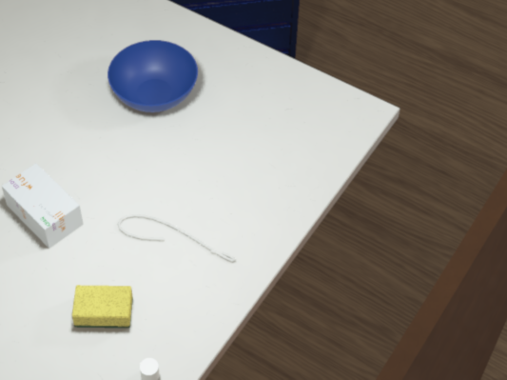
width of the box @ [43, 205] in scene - 0.08 m.
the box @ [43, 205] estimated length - 0.14 m.
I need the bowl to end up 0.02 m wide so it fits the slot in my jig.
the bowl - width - 0.17 m.
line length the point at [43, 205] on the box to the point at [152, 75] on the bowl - 0.39 m.
